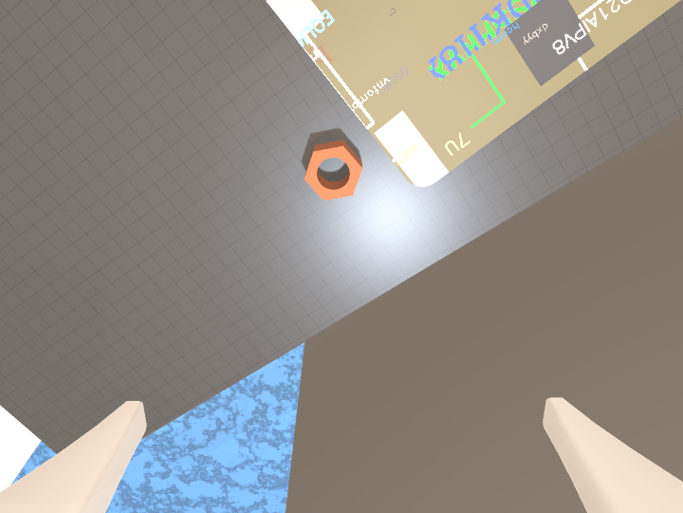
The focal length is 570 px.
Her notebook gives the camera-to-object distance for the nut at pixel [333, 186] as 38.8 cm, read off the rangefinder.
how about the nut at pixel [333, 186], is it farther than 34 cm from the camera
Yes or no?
yes
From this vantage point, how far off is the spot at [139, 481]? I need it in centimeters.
188.8
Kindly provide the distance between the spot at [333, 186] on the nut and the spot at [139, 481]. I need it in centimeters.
182.5
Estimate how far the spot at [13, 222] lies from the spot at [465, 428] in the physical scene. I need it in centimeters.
54.6
